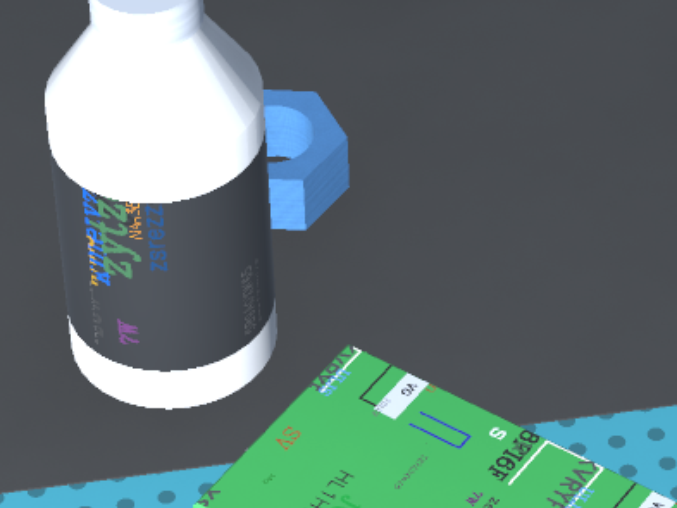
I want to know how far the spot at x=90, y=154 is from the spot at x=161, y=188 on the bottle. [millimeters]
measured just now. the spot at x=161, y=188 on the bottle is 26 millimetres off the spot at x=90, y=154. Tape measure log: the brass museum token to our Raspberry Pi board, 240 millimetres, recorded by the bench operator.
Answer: 26 millimetres
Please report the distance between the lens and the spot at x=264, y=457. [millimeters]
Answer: 1231 millimetres
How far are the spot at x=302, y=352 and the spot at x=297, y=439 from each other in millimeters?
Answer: 156 millimetres
